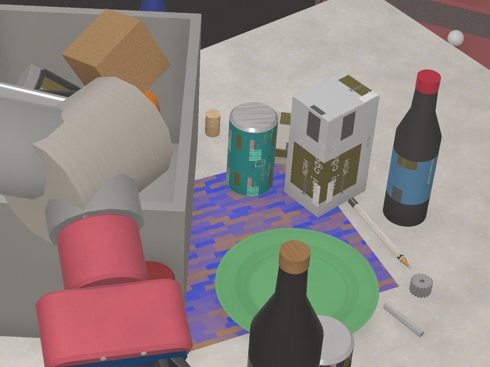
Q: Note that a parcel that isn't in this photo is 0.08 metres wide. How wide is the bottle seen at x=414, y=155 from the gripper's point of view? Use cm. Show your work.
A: Depth ≈ 157.6 cm
Endpoints: (393, 143), (438, 151)
Span in pixels = sqrt((438 - 393)^2 + (151 - 143)^2) = 46 px
Focal length ≈ 1210 px
Actual span = depth * span in pixels / focal length = 157.6 * 46 / 1210 = 6.0 cm
